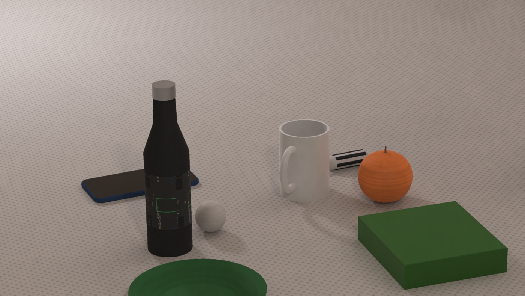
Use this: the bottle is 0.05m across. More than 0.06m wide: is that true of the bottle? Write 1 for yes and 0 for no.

0

